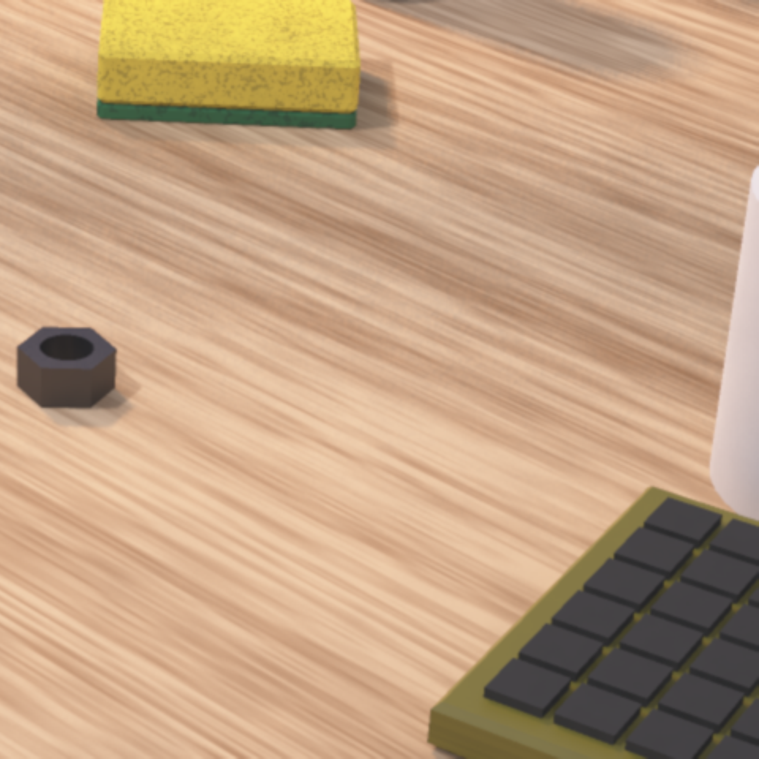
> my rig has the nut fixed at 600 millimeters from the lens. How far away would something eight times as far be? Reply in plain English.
Going by the figure you gave, it's 4800 millimeters.
